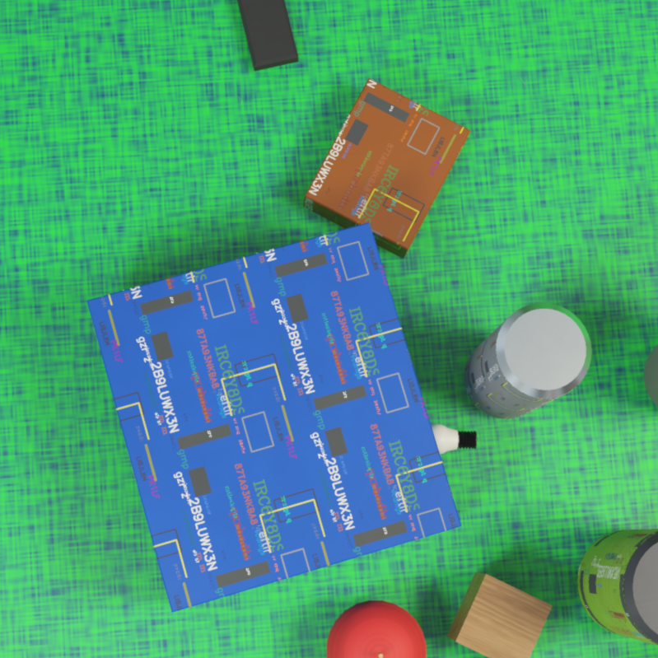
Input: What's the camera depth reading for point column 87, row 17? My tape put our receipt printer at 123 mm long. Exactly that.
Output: 893 mm
